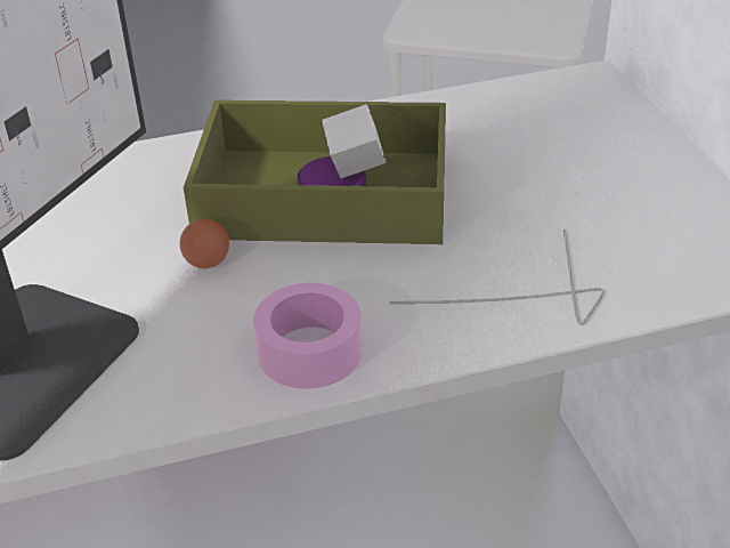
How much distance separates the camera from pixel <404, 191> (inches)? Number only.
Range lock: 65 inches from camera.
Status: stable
65
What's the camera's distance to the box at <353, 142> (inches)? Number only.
68.2
